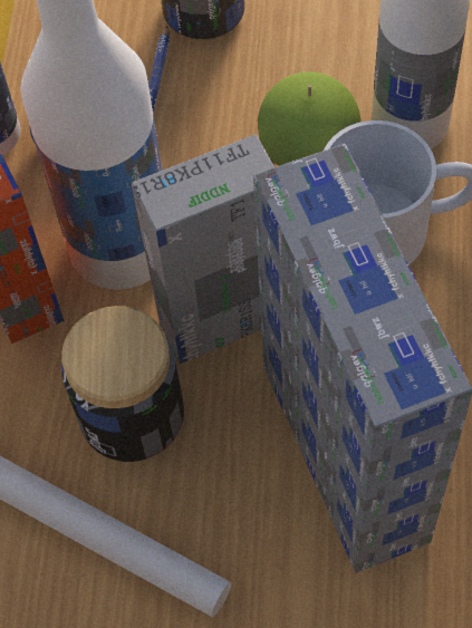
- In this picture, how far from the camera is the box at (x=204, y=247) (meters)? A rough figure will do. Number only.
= 0.82
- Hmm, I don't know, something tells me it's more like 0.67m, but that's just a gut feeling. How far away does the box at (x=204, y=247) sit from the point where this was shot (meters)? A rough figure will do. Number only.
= 0.82
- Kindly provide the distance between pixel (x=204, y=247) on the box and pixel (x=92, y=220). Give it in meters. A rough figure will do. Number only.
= 0.1
